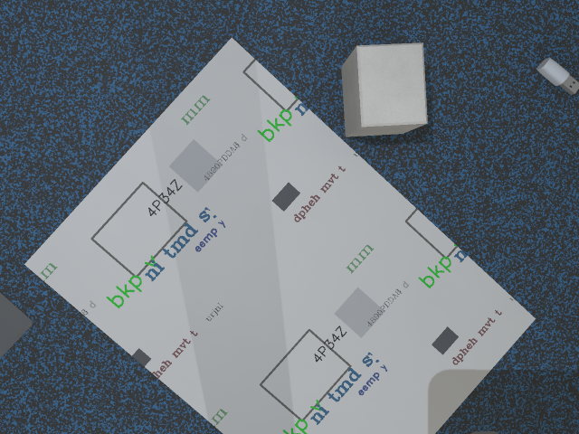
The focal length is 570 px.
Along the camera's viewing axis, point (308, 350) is 15.9 inches out.
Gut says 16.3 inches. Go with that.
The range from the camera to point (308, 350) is 15.9 inches.
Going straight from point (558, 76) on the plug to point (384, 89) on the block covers 5.7 inches.
